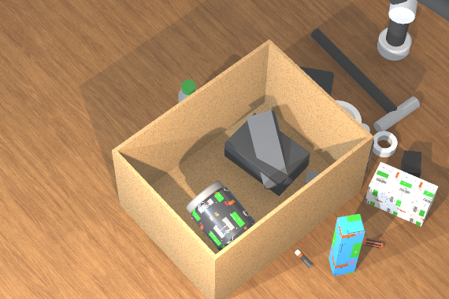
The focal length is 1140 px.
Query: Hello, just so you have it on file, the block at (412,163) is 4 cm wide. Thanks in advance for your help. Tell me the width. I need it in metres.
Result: 0.04 m.
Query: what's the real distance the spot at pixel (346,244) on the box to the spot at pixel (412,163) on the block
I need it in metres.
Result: 0.29 m.
